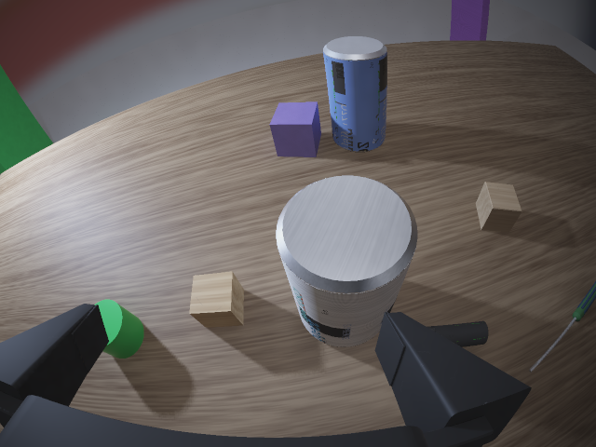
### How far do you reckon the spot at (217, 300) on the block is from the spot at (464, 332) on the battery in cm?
18.7

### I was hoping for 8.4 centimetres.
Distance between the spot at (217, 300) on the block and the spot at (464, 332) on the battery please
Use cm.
18.7

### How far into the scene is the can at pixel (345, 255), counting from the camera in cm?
13.9

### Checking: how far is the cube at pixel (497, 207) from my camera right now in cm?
23.2

